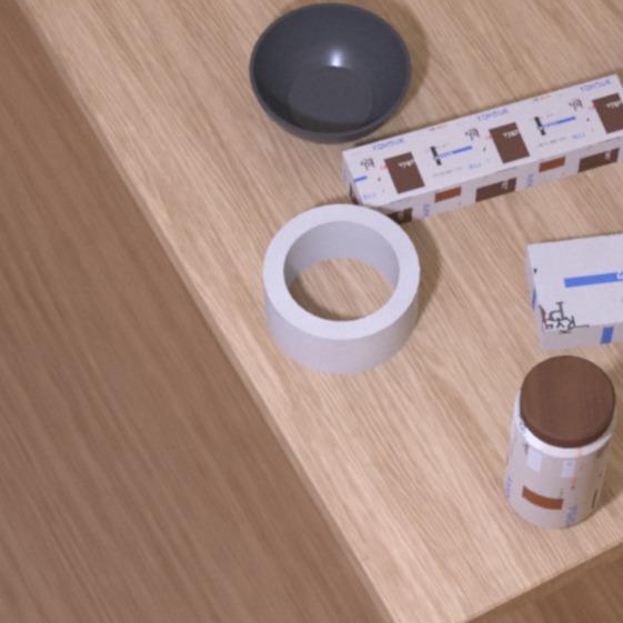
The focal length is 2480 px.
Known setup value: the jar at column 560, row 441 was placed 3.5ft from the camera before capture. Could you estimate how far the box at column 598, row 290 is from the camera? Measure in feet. 3.9ft
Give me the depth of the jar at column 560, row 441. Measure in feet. 3.5ft
